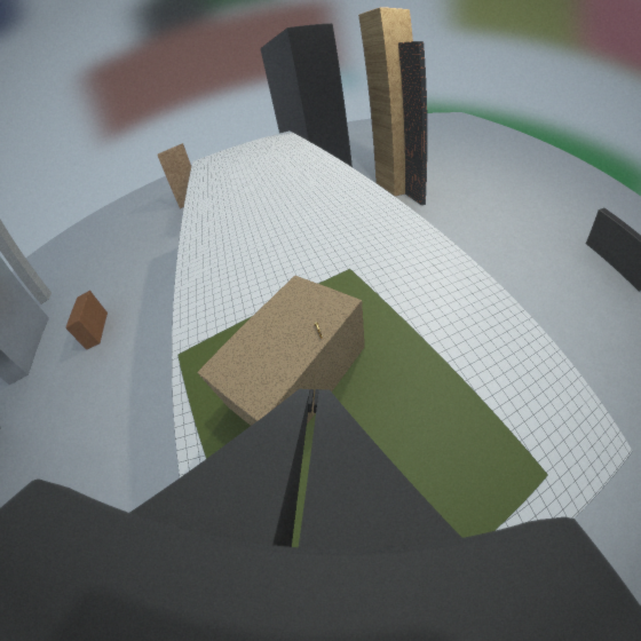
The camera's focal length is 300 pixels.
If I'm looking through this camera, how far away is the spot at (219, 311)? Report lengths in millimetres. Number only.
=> 534
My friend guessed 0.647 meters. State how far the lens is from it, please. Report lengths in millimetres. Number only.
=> 534
